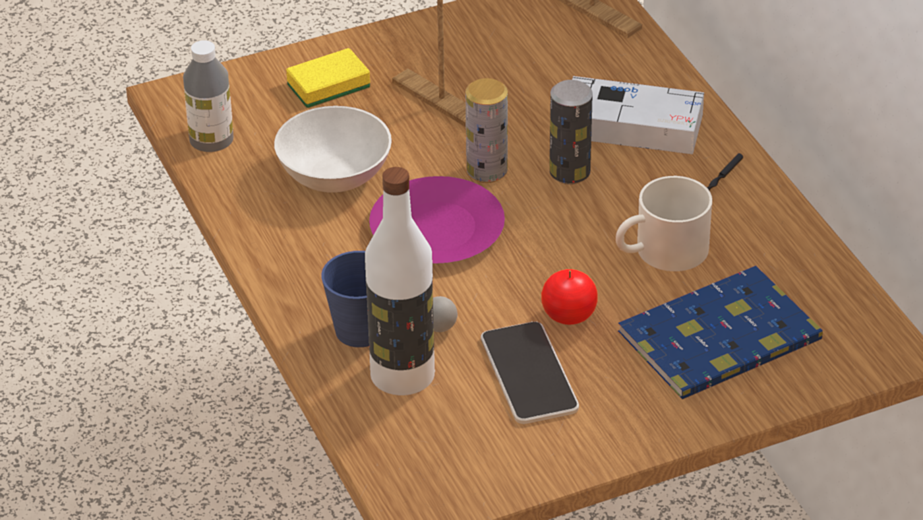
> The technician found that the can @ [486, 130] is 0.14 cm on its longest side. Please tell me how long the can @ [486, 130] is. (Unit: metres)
I think there's been a mix-up: it looks like 0.14 m, not 0.14 cm.
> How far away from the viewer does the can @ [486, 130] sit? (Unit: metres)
3.31 m
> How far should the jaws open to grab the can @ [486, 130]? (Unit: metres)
0.05 m
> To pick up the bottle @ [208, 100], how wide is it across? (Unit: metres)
0.06 m
